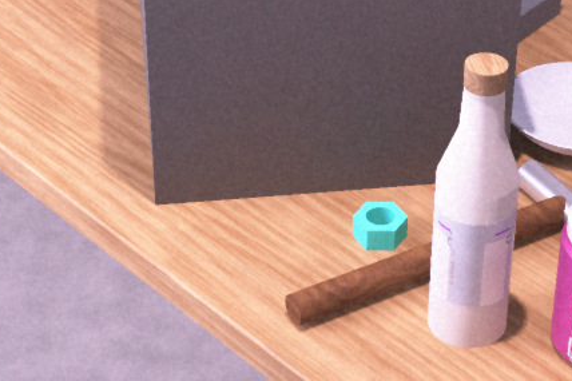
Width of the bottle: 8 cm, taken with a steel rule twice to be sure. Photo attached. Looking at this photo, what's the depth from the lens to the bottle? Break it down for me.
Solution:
Real size ≈ 8.0 cm, as given
Edge pixels: (434, 197), (516, 202)
Size in pixels = sqrt((516 - 434)^2 + (202 - 197)^2) = 82 px
Focal length ≈ 1590 px
Depth = focal length * real size / size in pixels = 1590 * 8.0 / 82 = 155.1 cm
